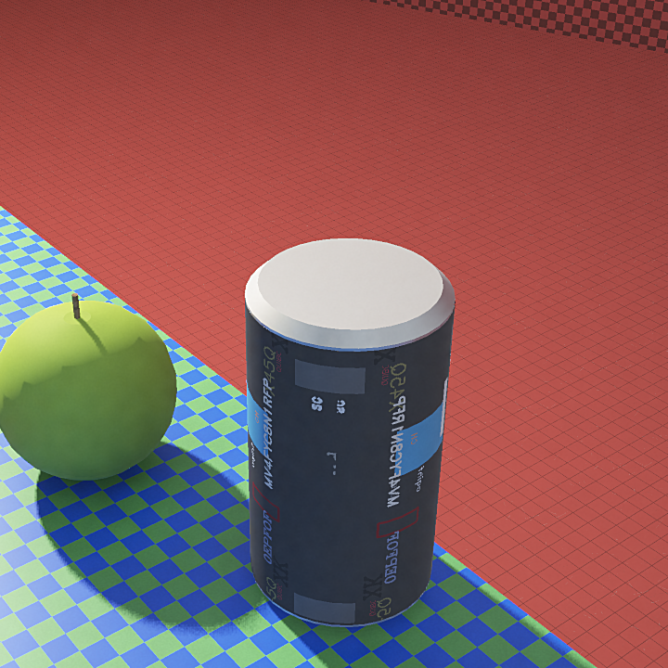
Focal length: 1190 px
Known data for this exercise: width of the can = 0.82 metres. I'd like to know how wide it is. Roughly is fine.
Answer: Roughly 0.06 metres. The 0.82 metres figure must have the wrong number or unit.
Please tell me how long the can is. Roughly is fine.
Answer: 0.13 metres
